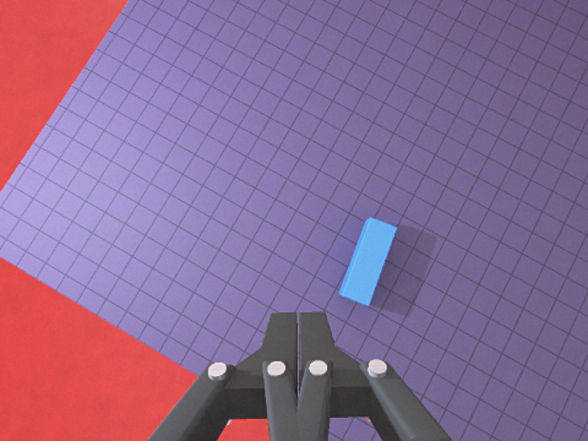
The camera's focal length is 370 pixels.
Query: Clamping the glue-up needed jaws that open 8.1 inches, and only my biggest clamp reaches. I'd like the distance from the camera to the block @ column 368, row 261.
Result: About 16.1 inches from the camera.
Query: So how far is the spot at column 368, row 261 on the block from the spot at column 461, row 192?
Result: Roughly 6.2 inches in a straight line.
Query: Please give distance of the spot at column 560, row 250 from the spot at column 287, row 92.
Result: I'd say 15.5 inches.
